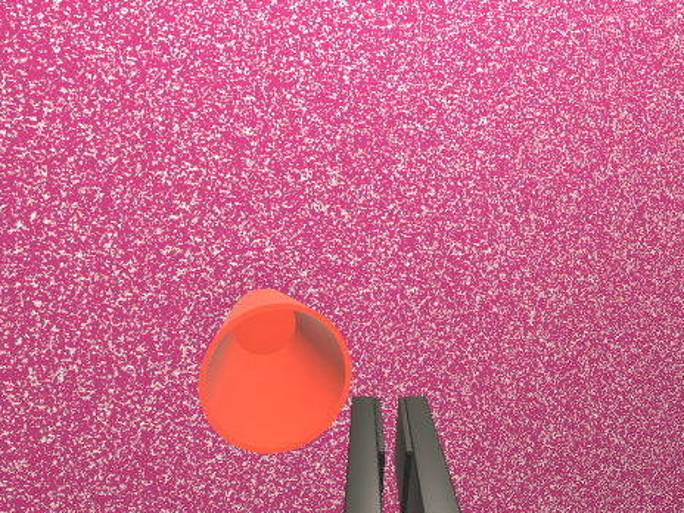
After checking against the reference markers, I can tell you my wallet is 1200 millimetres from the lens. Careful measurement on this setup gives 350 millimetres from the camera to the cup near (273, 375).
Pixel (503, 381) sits 456 millimetres from the camera.
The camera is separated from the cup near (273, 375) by 350 millimetres.
